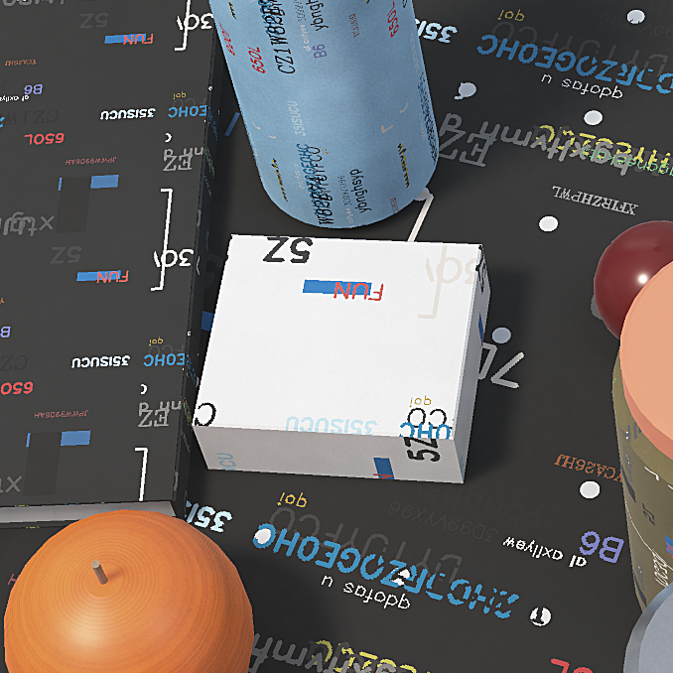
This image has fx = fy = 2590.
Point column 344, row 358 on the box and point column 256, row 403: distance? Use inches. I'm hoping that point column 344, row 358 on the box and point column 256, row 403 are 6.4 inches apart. 1.2
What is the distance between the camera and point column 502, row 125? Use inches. 35.5
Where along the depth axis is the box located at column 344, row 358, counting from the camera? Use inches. 32.4
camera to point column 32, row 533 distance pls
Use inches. 33.1
